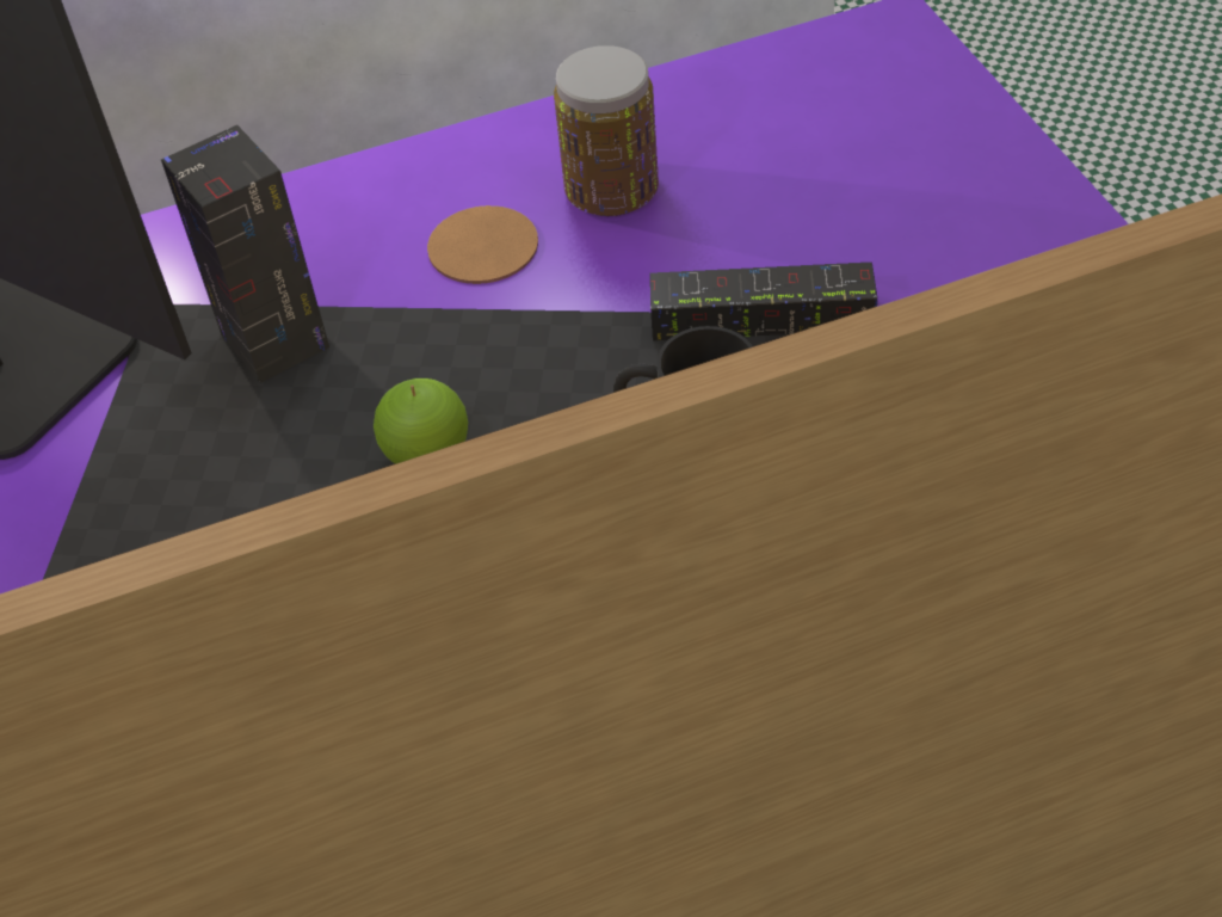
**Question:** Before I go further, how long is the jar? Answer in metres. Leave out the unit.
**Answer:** 0.15

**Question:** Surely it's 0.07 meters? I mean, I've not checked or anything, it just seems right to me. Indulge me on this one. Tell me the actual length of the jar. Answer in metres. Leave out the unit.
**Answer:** 0.15

